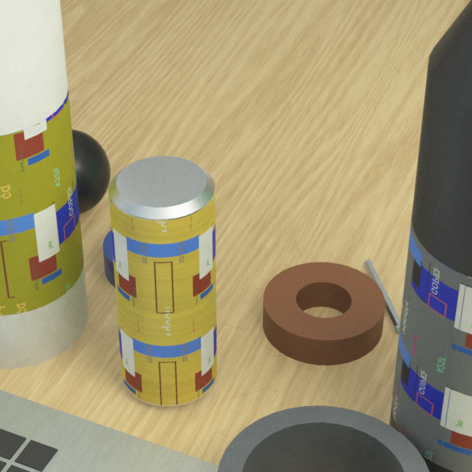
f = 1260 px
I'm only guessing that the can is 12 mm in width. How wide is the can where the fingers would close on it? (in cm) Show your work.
Distance from the camera ≈ 64.7 cm
Endpoints: (114, 282), (215, 279)
Apparent size = √((215 − 114)² + (282 − 279)²) = 101 px
Physical size = distance from the camera × apparent size / focal length = 64.7 × 101 / 1260 = 5.2 cm
